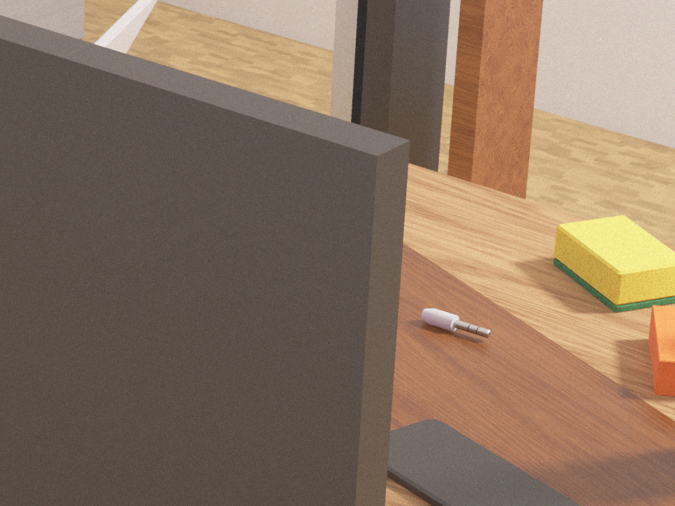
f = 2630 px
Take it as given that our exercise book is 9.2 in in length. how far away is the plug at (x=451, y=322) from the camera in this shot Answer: 78.2 in
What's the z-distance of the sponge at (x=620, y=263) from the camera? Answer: 80.3 in
